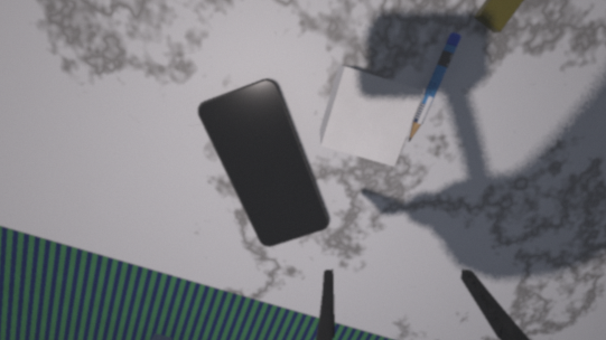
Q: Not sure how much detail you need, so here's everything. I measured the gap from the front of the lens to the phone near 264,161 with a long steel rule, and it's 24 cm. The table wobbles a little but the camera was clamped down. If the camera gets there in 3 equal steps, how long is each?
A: 8 cm
